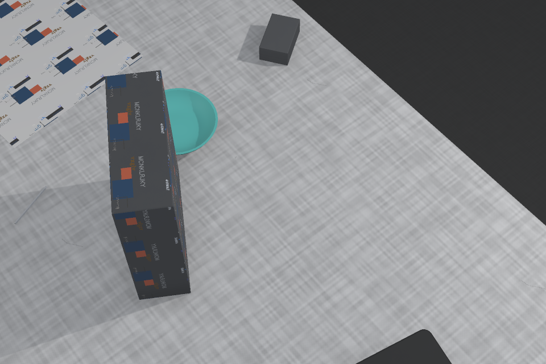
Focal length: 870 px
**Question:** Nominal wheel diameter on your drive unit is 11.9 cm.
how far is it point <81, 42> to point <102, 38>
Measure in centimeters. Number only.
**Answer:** 2.8

